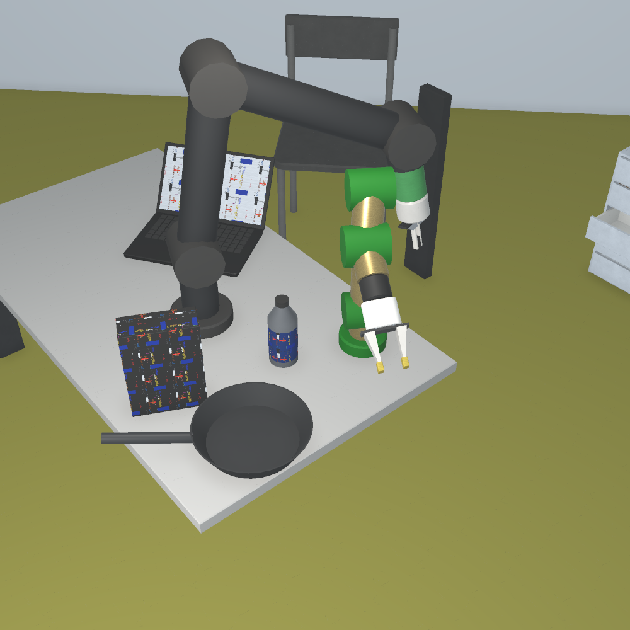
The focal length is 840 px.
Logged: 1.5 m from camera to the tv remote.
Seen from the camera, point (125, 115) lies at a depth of 4.34 m.
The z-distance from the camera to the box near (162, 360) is 1.64 m.
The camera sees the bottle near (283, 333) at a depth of 1.77 m.
